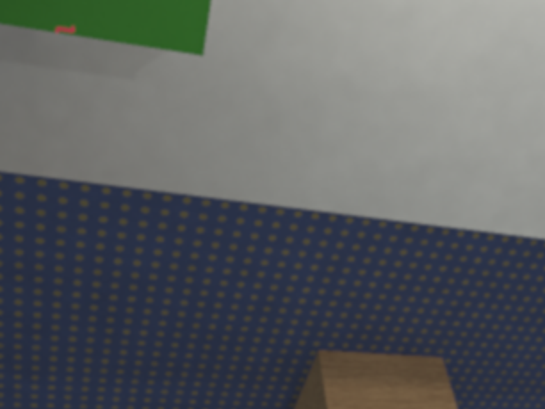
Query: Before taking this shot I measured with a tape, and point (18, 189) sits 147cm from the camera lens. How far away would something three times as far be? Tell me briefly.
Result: That comes to 441cm.
